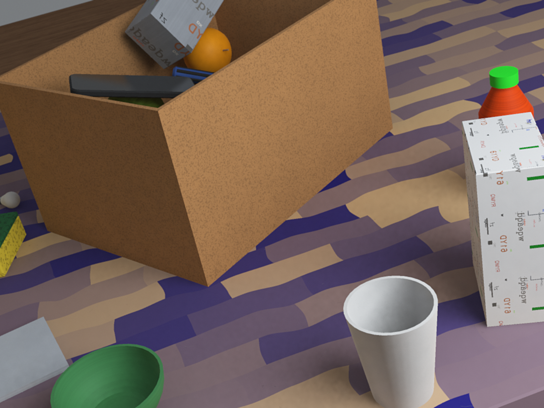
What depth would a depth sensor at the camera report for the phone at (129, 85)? Approximately 993 millimetres
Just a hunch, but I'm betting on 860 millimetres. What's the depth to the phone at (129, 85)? Approximately 993 millimetres
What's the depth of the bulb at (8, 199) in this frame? Approximately 1174 millimetres
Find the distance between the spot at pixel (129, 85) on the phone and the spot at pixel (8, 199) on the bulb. Approximately 305 millimetres
